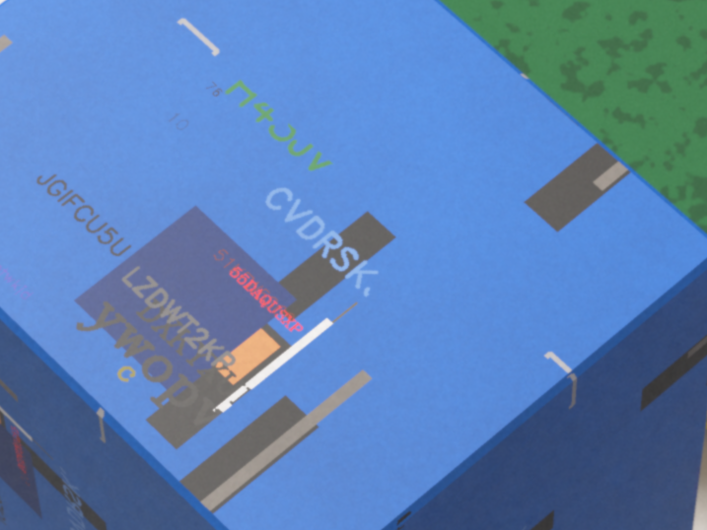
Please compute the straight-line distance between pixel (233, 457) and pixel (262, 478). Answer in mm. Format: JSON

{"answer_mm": 4}

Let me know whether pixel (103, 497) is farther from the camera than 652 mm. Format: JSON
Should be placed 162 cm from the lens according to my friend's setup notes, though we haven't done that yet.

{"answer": false}

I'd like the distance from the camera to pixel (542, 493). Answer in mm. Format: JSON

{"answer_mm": 468}

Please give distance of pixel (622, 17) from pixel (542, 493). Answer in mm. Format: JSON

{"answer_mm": 176}

